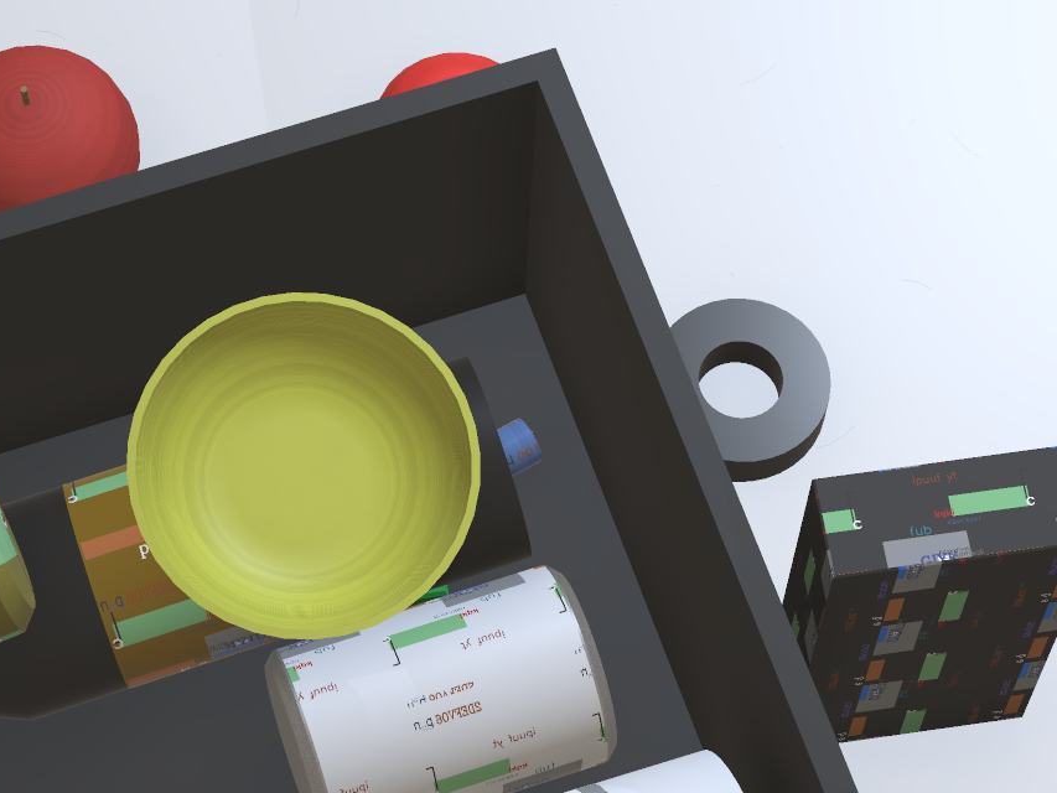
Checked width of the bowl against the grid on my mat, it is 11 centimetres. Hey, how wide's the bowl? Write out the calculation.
True size = 11.0 cm, as given
No estimate is needed, so the answer is 11.0 cm.
